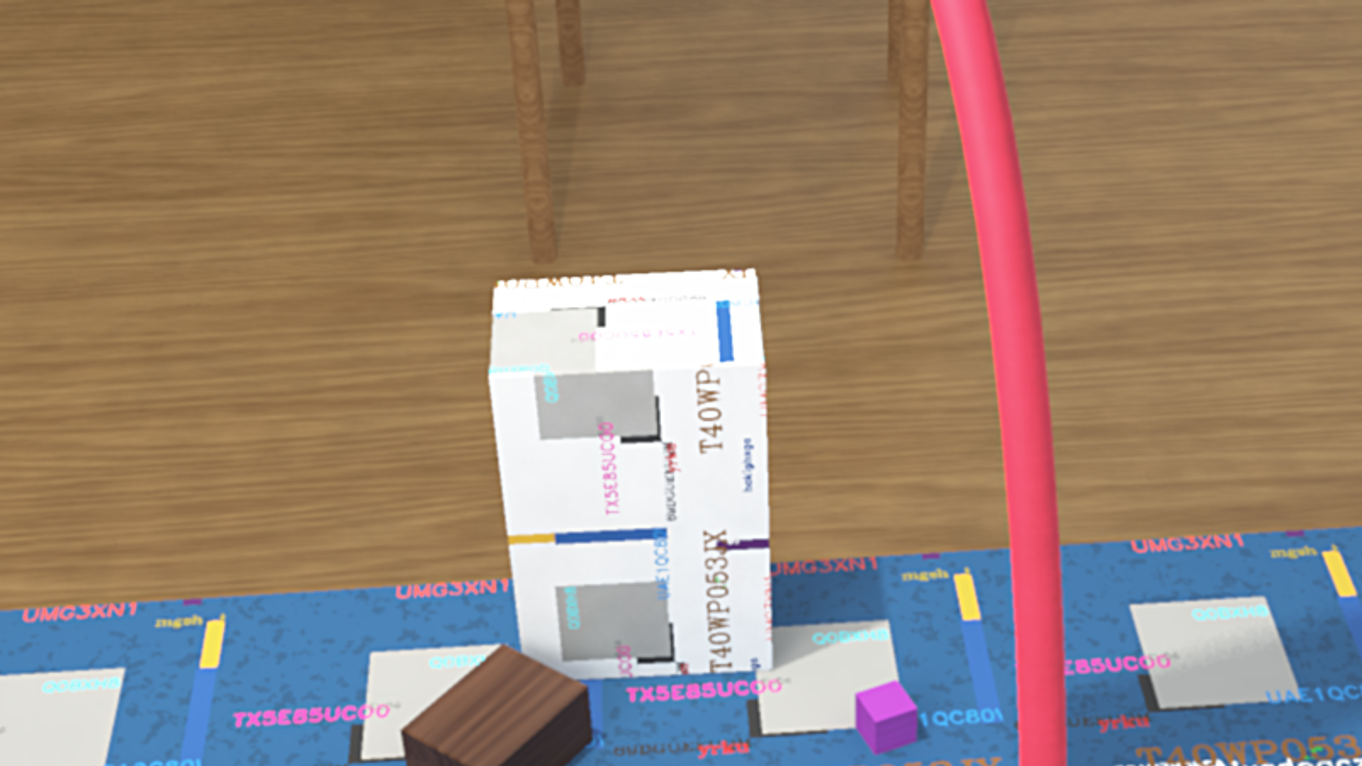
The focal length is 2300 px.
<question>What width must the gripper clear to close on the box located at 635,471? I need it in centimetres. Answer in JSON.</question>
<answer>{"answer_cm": 10.5}</answer>
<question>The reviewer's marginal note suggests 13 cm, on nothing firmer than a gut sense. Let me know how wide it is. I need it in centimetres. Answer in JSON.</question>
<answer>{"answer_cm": 10.5}</answer>
